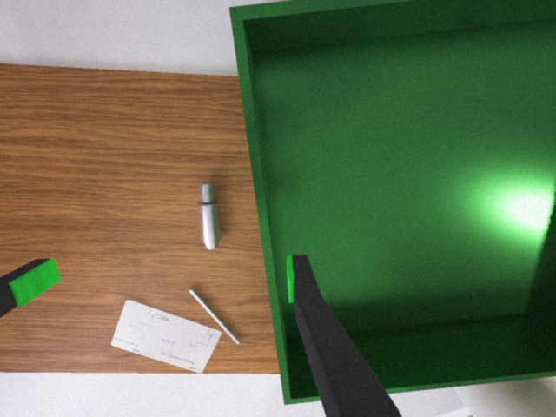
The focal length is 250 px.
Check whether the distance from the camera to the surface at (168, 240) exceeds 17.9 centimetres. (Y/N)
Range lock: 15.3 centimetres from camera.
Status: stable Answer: N
